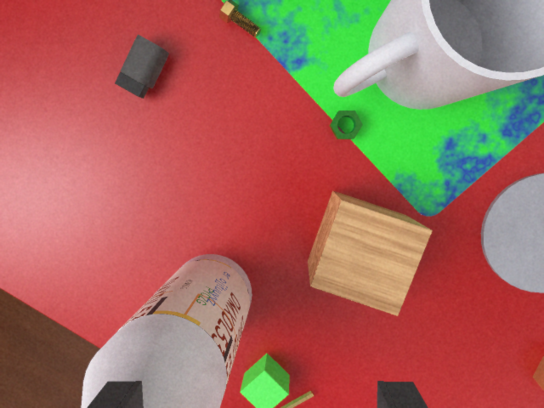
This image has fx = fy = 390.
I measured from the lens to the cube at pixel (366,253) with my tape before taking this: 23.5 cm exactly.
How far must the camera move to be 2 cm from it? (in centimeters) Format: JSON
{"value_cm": 21.5}
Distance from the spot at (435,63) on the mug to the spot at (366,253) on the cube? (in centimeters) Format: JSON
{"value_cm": 11.2}
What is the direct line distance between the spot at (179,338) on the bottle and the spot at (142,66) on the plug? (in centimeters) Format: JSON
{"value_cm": 18.5}
